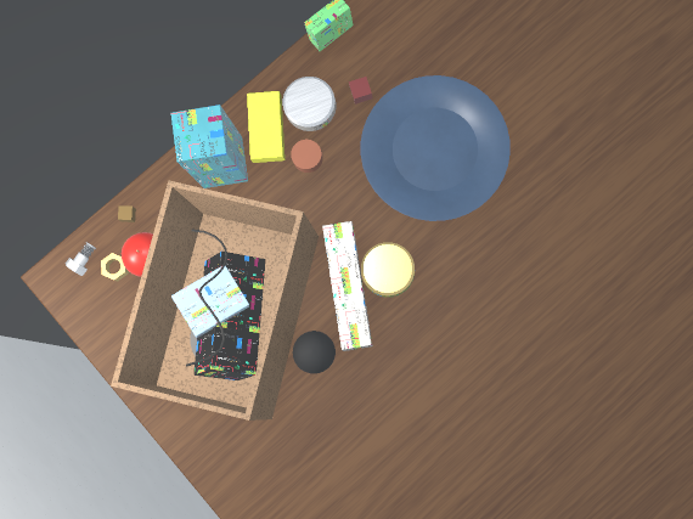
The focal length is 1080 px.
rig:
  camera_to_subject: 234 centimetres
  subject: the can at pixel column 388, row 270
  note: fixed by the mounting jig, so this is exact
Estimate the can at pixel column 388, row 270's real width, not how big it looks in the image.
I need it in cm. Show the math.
Depth = 234.0 cm (as stated)
Edges: (361, 269), (413, 269)
Size in pixels = 413 - 361 = 52 px
True size = depth × size in pixels / focal length = 234.0 × 52 / 1080 = 11.3 cm
